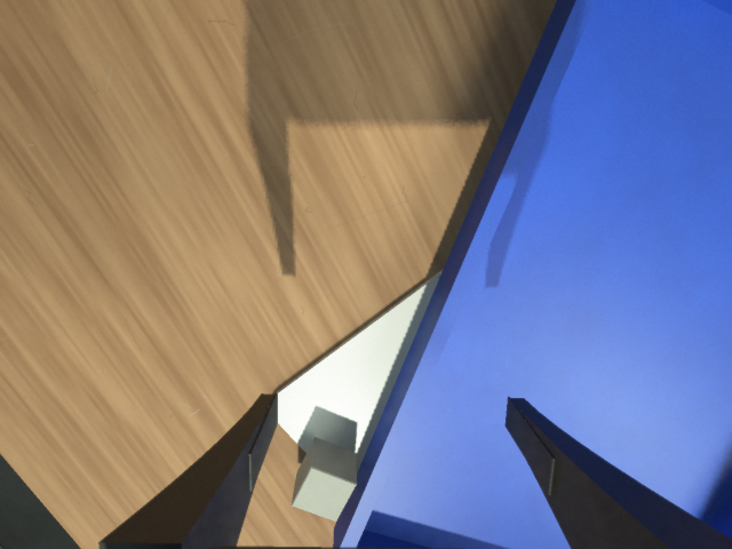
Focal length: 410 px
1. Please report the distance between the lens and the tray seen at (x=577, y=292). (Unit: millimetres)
172
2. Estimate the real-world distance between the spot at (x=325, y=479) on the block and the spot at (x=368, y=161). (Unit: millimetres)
129
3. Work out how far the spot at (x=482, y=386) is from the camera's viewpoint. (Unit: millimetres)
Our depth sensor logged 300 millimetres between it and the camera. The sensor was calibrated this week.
300
